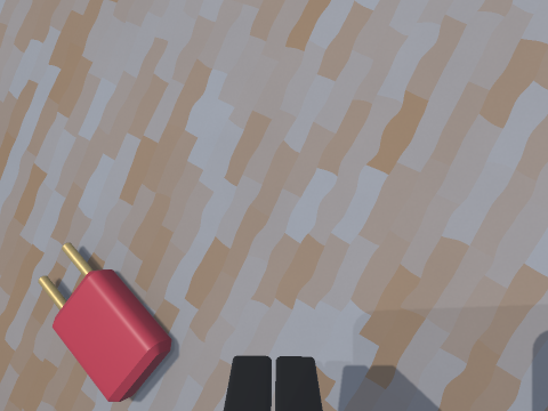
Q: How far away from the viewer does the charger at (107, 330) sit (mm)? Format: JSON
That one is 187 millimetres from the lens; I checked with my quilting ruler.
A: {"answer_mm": 187}
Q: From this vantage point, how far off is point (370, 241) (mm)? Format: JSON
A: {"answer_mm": 167}
